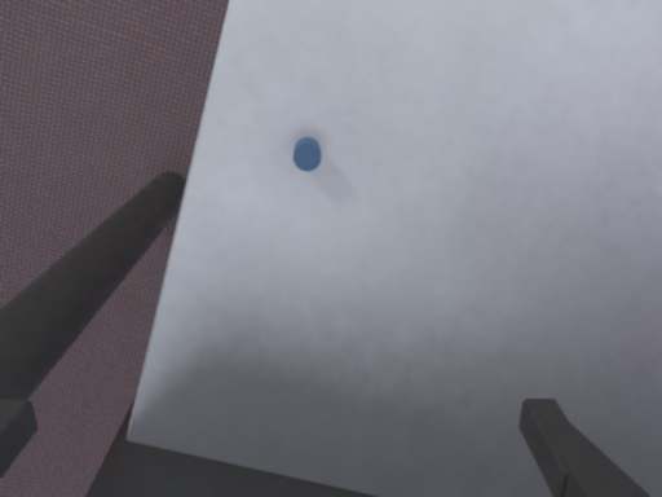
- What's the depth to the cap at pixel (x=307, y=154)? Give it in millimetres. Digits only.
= 378
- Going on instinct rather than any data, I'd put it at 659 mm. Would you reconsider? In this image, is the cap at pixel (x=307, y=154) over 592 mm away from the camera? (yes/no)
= No
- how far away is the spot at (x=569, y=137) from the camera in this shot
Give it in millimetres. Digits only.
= 409
